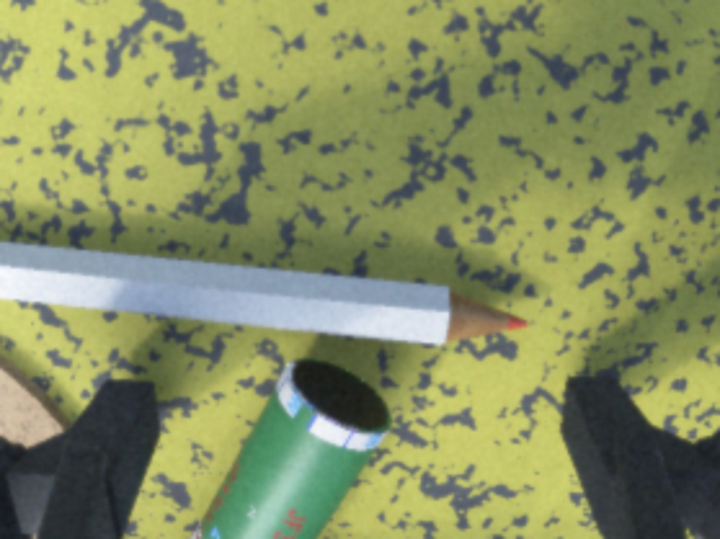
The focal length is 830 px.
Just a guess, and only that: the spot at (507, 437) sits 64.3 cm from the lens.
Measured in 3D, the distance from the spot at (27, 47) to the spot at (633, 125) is 10.5 cm.
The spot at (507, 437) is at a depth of 15.8 cm.
